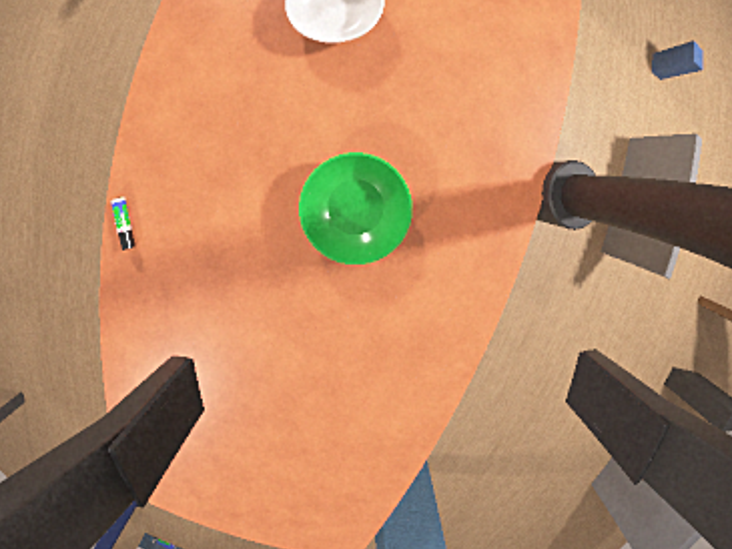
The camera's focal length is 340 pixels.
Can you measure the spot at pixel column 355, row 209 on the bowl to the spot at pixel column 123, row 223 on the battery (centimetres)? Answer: 30.8 cm
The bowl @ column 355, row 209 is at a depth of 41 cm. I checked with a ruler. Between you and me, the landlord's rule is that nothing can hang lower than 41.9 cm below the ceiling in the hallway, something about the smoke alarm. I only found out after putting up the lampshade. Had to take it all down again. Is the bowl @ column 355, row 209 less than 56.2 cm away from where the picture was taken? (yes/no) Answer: Yes
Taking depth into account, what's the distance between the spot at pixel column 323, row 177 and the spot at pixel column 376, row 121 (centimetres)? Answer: 9.6 cm
